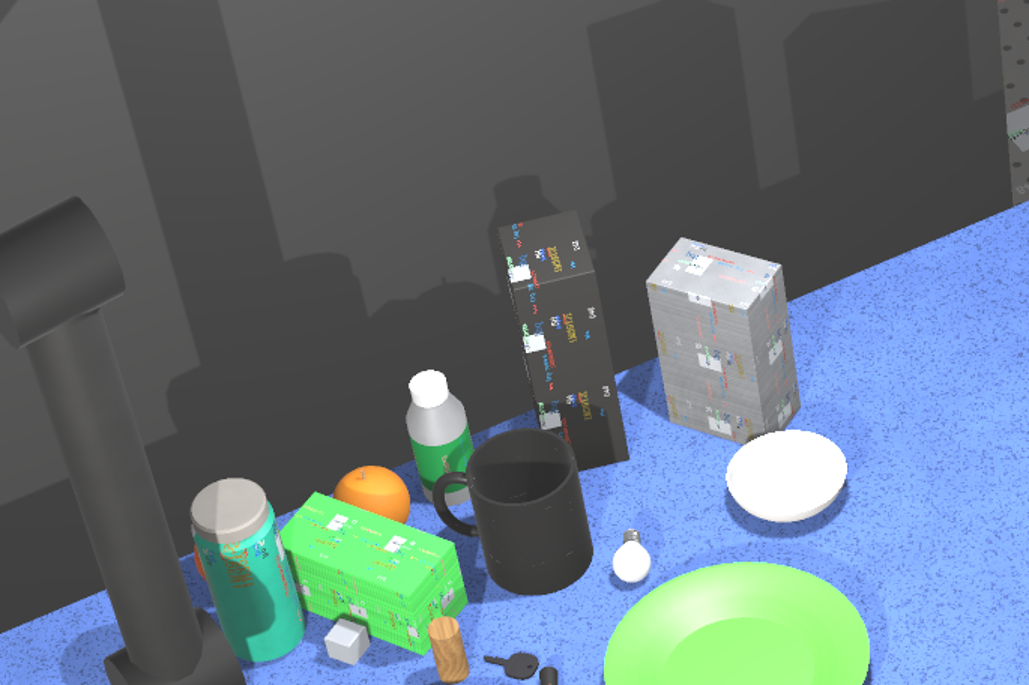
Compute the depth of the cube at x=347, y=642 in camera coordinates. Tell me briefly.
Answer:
The depth at the cube at x=347, y=642 is 9.2 ft.
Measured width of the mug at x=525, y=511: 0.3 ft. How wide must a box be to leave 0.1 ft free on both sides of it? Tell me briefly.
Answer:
That comes to 0.5 ft.
